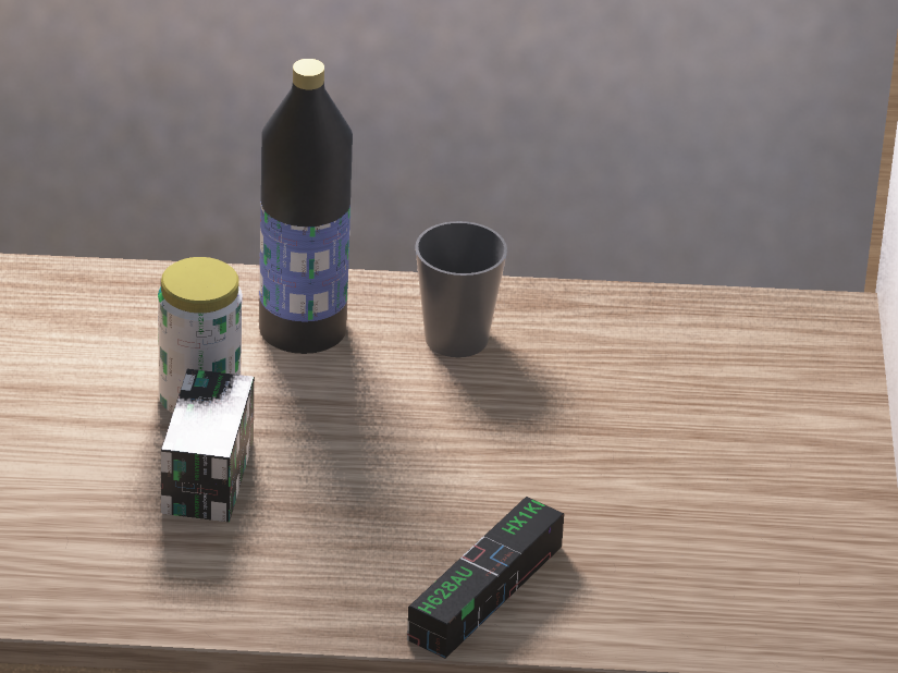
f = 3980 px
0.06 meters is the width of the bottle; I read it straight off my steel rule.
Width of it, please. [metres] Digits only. 0.06
